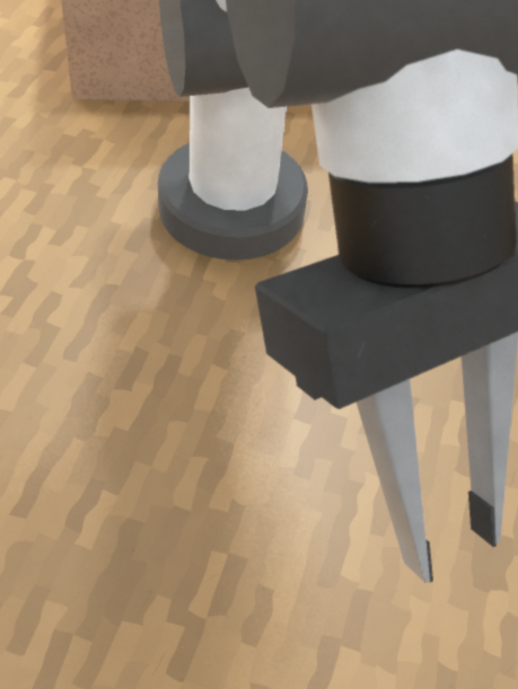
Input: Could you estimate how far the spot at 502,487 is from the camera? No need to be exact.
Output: Around 39 cm
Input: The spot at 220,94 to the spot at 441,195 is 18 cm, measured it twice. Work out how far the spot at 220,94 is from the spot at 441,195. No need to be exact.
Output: 18 cm
